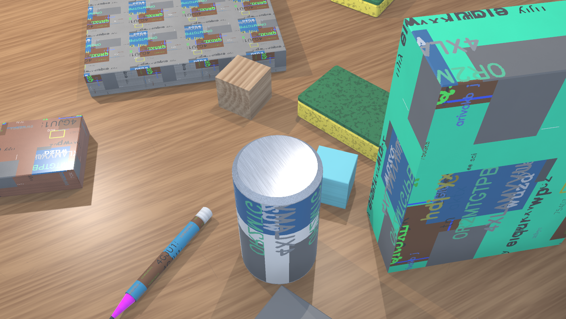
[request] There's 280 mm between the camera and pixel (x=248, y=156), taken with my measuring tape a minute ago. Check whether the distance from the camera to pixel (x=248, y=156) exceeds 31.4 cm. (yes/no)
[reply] no
